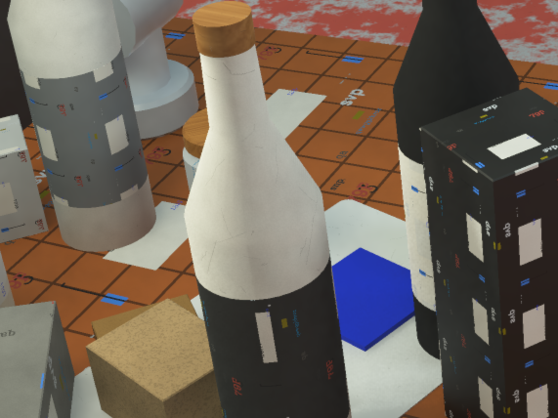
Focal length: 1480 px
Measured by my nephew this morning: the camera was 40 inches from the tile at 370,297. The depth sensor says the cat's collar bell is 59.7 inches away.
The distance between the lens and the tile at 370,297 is 40 inches.
